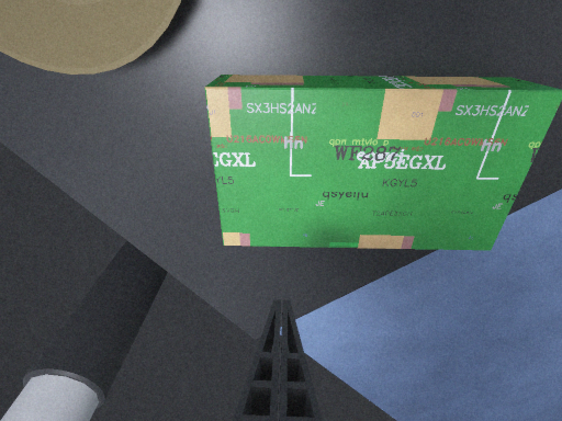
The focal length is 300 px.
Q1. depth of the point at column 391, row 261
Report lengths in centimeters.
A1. 25.8 cm.

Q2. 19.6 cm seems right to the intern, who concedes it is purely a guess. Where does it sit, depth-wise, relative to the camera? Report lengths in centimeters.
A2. 25.8 cm.

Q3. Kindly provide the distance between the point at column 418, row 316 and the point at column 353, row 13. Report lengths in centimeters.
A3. 26.5 cm.

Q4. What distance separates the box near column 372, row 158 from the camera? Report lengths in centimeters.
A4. 16.4 cm.

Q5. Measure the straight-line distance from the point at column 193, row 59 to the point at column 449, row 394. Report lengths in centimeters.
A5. 44.5 cm.

